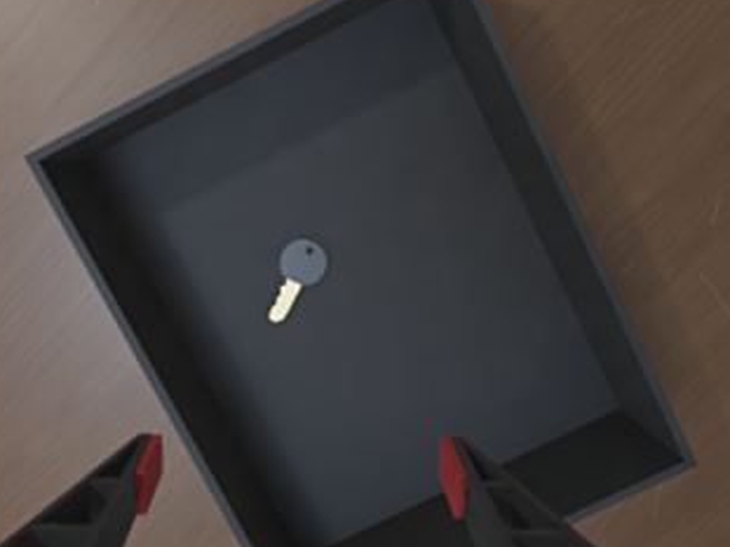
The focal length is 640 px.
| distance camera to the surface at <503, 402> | 36 cm |
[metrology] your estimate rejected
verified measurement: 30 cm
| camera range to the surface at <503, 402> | 30 cm |
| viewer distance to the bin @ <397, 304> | 29 cm |
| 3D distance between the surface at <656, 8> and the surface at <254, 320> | 22 cm |
